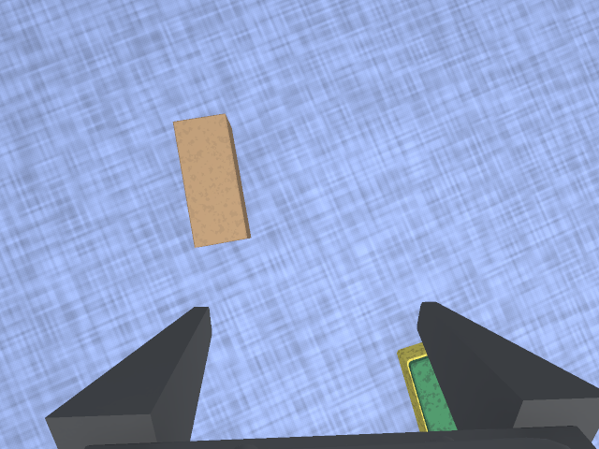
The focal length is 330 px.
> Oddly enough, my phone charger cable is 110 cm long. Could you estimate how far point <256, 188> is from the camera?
Around 26.7 cm
